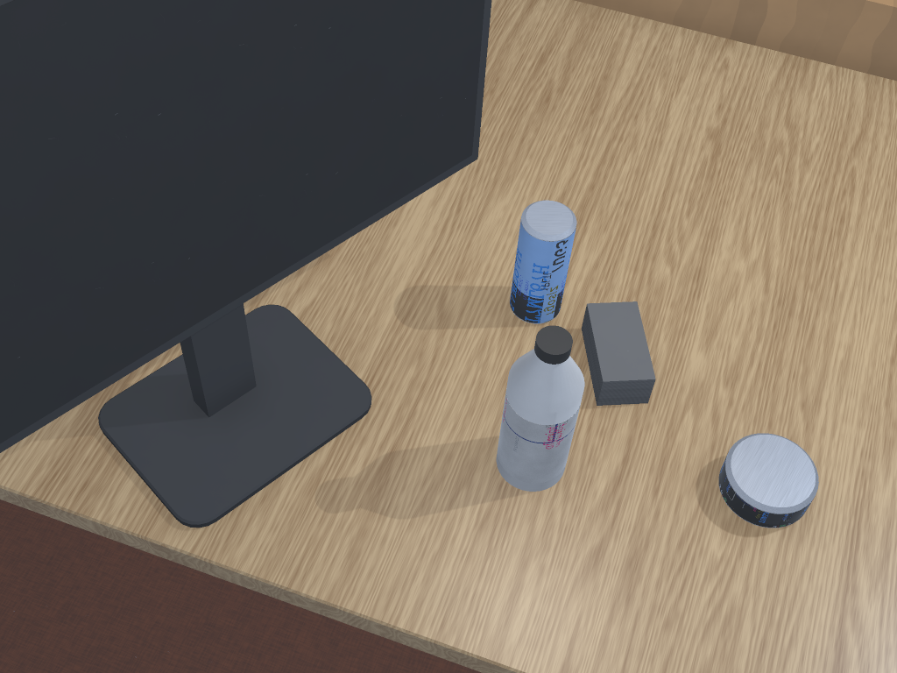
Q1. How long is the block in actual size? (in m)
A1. 0.104

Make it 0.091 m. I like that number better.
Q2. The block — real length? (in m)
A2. 0.104

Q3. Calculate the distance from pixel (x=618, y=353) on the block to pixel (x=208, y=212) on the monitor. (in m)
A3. 0.431

